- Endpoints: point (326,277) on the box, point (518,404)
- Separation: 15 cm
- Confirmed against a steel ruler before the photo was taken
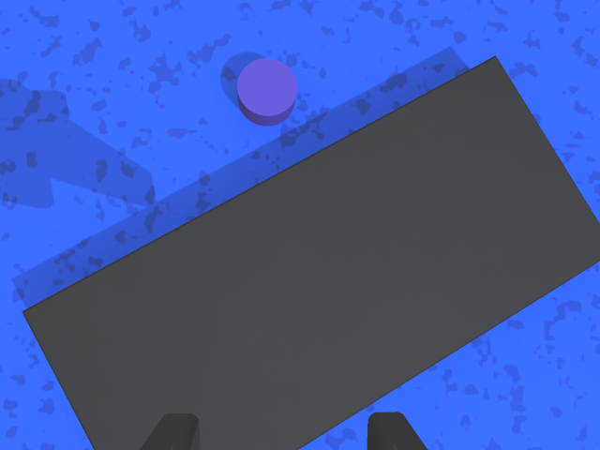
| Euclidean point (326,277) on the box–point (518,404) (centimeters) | 15 |
